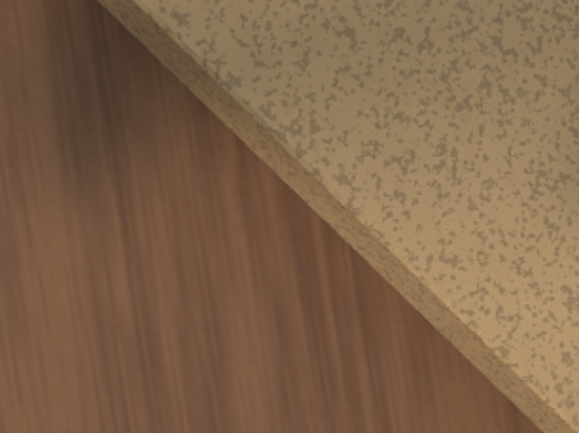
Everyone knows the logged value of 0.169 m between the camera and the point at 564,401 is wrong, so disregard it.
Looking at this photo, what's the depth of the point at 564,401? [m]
Approximately 0.149 m.
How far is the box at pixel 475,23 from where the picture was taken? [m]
Approximately 0.143 m.
